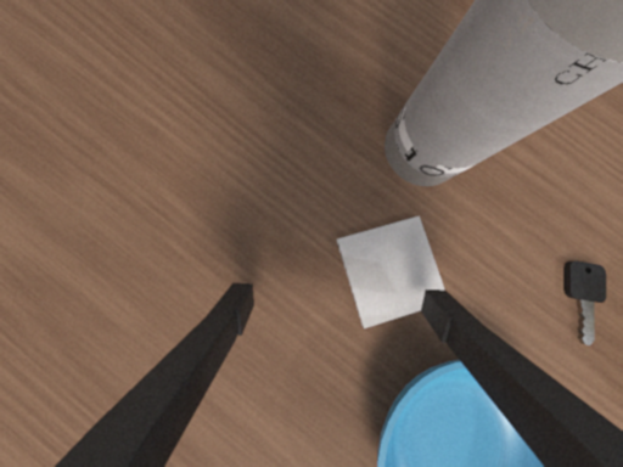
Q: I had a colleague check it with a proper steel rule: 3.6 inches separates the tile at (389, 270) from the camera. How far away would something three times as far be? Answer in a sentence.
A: Going by the figure you gave, it's 10.8 inches.
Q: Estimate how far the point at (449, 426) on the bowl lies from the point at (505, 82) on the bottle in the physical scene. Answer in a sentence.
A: I get 4.4 inches.
